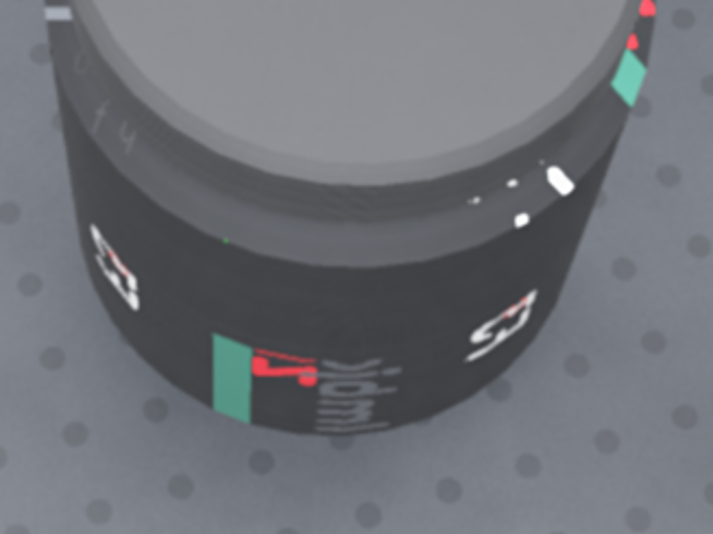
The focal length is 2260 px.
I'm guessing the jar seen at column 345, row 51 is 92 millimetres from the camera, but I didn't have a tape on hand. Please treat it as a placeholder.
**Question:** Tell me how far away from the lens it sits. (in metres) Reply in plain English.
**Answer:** It's about 0.273 m away.

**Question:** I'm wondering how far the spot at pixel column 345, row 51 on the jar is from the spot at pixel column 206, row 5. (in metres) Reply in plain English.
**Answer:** I get 0.018 m.

